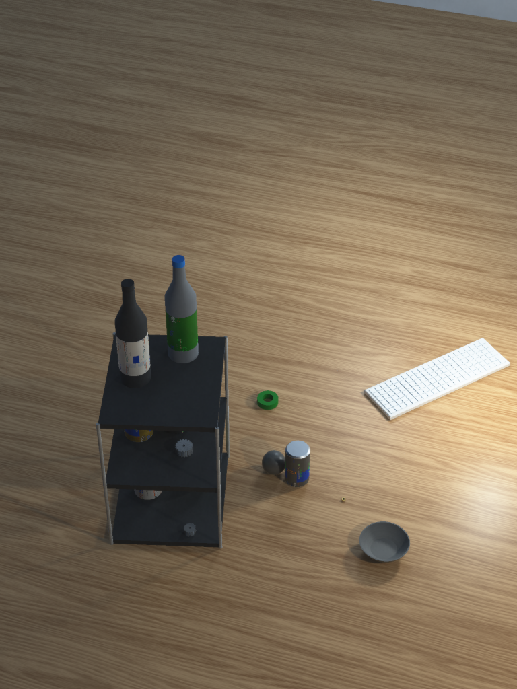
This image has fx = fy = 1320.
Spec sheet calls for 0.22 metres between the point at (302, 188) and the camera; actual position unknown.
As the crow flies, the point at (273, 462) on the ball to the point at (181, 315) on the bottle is 0.59 metres.
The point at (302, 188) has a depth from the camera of 4.57 metres.
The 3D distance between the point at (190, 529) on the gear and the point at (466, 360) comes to 1.03 metres.
